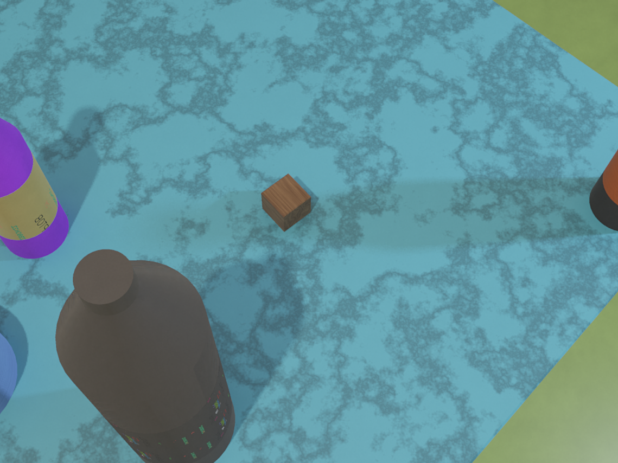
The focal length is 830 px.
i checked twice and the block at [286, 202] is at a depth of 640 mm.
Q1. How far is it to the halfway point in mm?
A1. That comes to 320 mm.

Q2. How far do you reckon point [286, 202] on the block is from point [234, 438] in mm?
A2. As the crow flies, point [286, 202] on the block to point [234, 438] is 180 mm.

